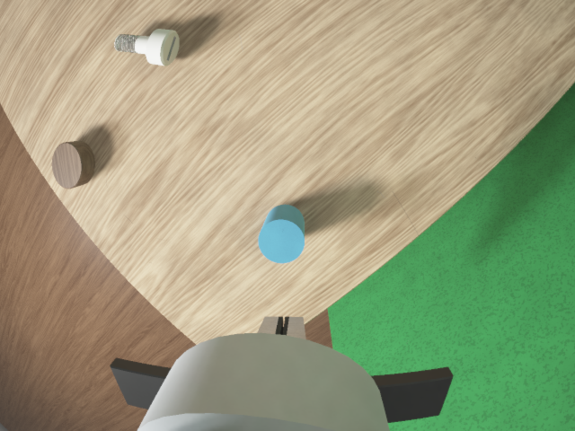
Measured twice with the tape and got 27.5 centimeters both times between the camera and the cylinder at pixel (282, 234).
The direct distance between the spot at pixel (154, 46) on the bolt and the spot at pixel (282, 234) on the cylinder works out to 22.9 centimeters.
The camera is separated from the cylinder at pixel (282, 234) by 27.5 centimeters.
